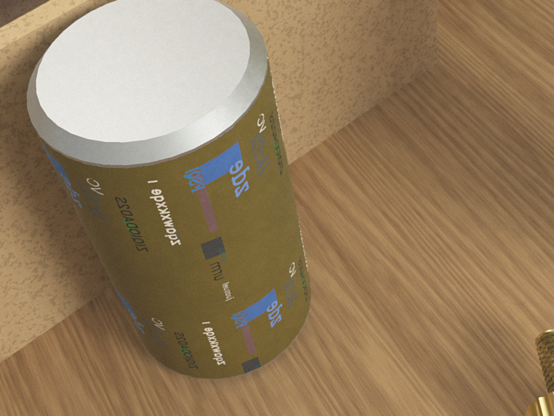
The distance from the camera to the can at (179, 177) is 0.223 m.
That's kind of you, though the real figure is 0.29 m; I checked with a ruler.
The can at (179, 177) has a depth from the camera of 0.29 m.
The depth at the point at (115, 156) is 0.283 m.
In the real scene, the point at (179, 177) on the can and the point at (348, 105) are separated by 0.209 m, point to point.
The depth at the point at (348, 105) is 0.481 m.
